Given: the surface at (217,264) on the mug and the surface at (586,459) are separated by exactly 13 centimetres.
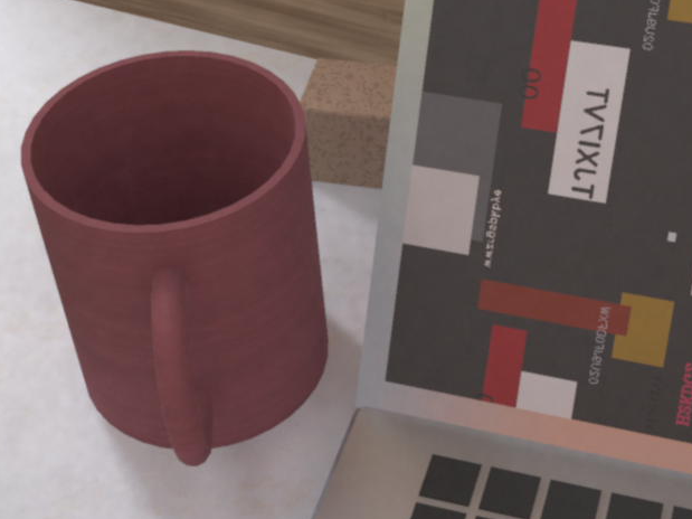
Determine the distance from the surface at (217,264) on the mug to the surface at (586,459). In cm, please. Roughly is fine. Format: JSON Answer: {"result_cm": 13}
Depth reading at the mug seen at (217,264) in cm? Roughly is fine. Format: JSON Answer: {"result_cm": 40}
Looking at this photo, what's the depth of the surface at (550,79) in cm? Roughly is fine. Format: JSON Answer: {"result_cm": 41}
